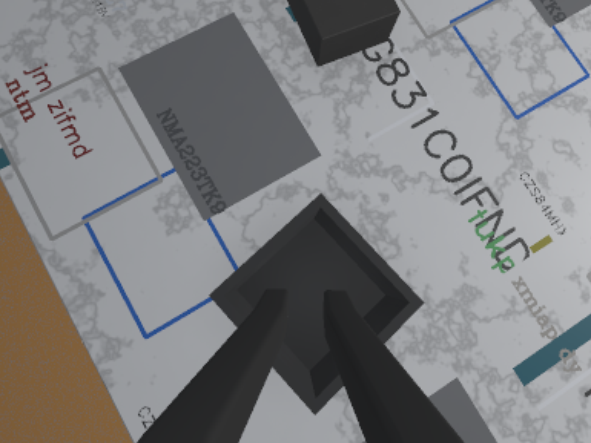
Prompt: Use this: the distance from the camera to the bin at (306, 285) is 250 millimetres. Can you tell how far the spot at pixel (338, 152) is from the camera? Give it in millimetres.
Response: 264 millimetres

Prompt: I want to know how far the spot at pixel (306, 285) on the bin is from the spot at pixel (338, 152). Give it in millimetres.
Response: 98 millimetres

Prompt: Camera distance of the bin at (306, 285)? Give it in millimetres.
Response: 250 millimetres

